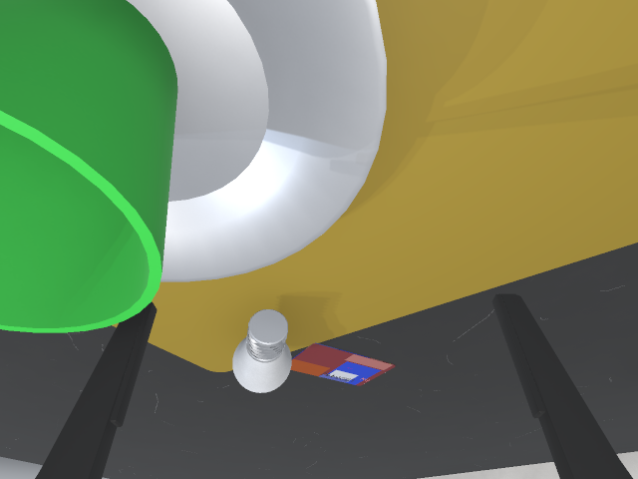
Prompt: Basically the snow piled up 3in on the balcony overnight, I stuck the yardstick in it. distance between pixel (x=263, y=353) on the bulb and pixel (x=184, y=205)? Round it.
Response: 4in

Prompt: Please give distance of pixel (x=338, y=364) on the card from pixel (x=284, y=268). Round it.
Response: 6in

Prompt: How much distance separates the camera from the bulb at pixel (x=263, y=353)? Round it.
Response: 10in

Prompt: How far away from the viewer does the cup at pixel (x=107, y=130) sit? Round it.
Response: 3in

